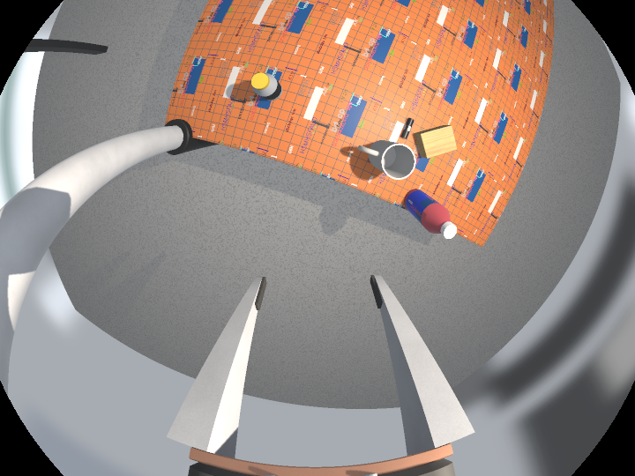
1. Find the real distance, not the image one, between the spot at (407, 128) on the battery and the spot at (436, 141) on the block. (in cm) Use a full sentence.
The segment joining the spot at (407, 128) on the battery and the spot at (436, 141) on the block has a length of 7 centimeters.
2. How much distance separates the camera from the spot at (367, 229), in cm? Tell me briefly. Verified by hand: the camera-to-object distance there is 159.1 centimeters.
The depth of the spot at (367, 229) is 159.1 centimeters.
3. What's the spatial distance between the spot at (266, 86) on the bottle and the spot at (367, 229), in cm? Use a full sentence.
Taking depth into account, the spot at (266, 86) on the bottle and the spot at (367, 229) are 138.3 centimeters apart.
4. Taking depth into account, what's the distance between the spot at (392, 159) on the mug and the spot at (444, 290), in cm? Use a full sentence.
The Euclidean distance from the spot at (392, 159) on the mug to the spot at (444, 290) measures 198.6 centimeters.
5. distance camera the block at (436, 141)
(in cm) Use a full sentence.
The range from the camera to the block at (436, 141) is 39.8 centimeters.
